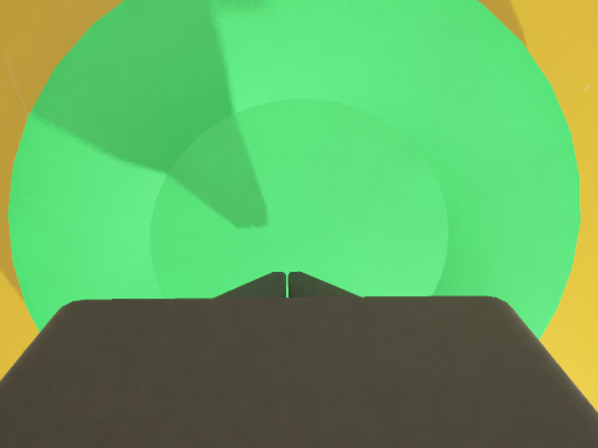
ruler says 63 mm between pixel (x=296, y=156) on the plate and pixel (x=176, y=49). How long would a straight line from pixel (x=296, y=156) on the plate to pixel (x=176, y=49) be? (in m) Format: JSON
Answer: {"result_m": 0.063}
